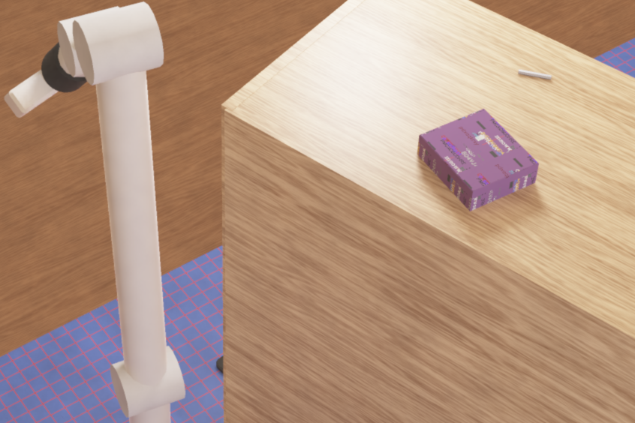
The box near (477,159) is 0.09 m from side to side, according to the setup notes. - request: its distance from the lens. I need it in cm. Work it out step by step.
Actual size = 9.0 cm, as given
Endpoints: (445, 124), (509, 192)
Size in pixels = √((509 - 445)² + (192 - 124)²) = 93 px
Focal length ≈ 1490 px
Distance from the camera = focal length × actual size / size in pixels = 1490 × 9.0 / 93 = 144.2 cm
